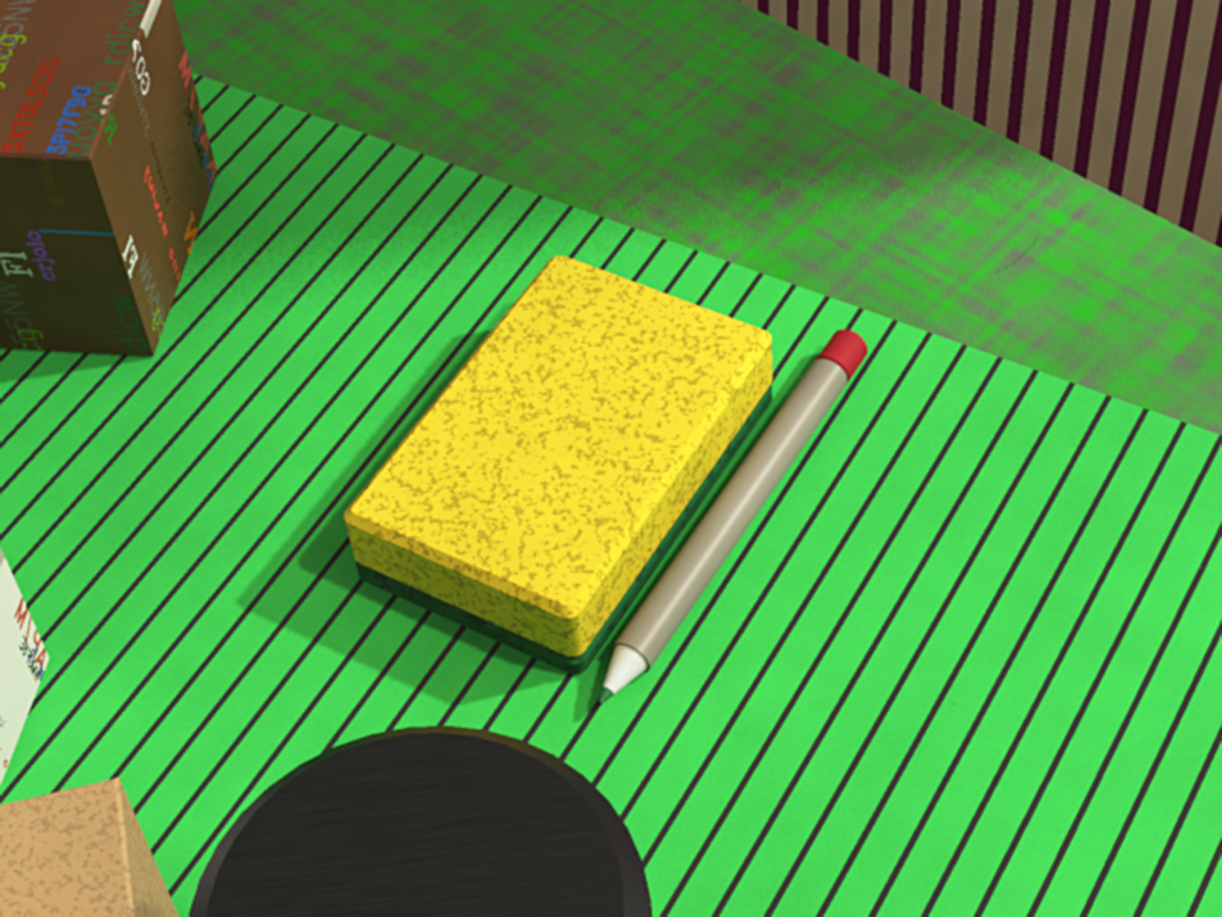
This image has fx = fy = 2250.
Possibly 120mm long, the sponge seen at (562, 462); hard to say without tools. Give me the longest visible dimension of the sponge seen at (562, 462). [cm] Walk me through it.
Distance ≈ 53.5 cm
Edges: (447, 617), (669, 296)
Size in the image = √((669 - 447)² + (617 - 296)²) = 390 px
Actual size = distance · size in the image / focal length = 53.5 · 390 / 2250 = 9.3 cm
